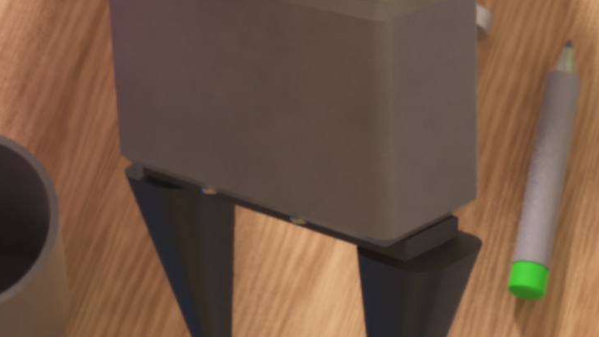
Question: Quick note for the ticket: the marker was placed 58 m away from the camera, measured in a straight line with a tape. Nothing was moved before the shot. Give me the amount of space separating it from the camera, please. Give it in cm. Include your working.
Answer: 58 m can't be right, so I'll go by the picture.
Real size ≈ 1.4 cm
Edges: (530, 166), (564, 172)
Size in the image = √((564 - 530)² + (172 - 166)²) = 35 px
Focal length ≈ 1720 px
Depth = focal length · real size / size in the image = 1720 · 1.4 / 35 = 68.8 cm
